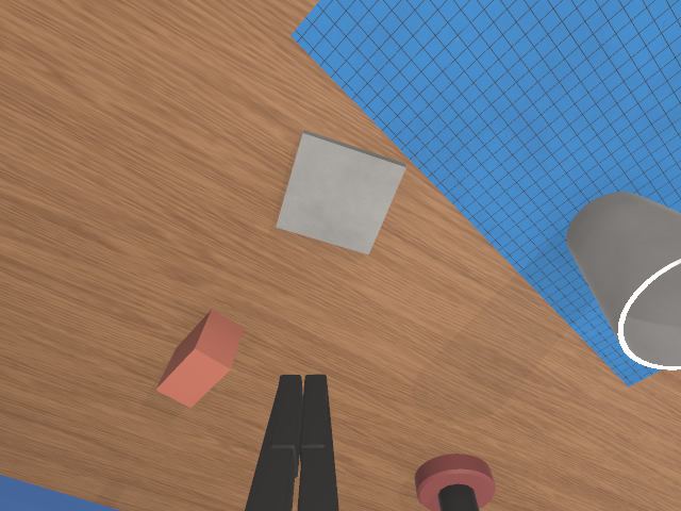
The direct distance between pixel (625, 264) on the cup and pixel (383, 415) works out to 28.7 cm.
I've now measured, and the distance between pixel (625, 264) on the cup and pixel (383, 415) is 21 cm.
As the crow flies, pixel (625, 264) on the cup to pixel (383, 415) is 21 cm.
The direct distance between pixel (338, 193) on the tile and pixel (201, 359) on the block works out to 12.7 cm.
